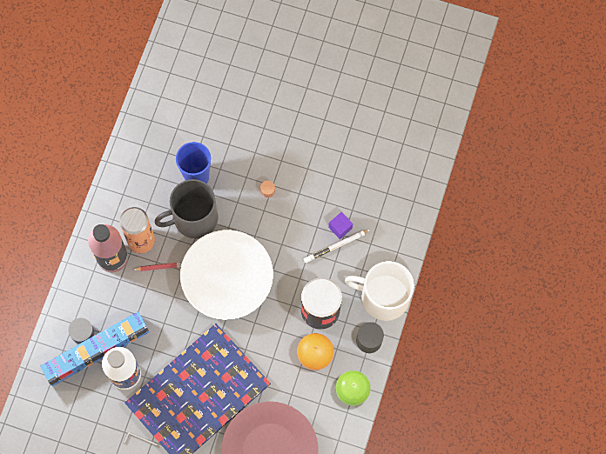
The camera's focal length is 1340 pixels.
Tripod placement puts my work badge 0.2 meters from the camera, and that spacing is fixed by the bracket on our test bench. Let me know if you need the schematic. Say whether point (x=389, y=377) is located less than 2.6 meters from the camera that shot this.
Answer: Nope.
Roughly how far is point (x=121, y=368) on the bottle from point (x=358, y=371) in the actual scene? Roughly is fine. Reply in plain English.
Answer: The Euclidean distance from point (x=121, y=368) on the bottle to point (x=358, y=371) measures 0.4 meters.
